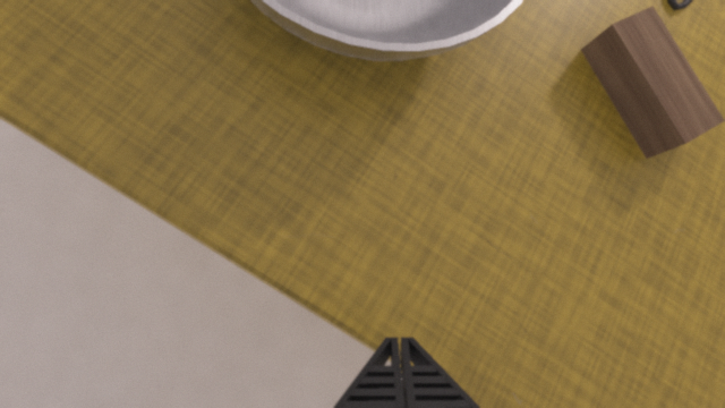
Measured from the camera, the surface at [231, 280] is 89.5 cm away.
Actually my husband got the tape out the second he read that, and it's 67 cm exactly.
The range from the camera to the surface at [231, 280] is 67 cm.
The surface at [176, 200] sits 13.5 cm from the camera.
